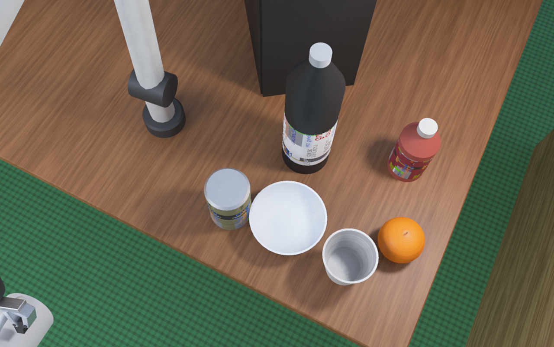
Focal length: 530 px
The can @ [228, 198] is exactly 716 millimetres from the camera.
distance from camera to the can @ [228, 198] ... 716 millimetres
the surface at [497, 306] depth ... 1159 millimetres
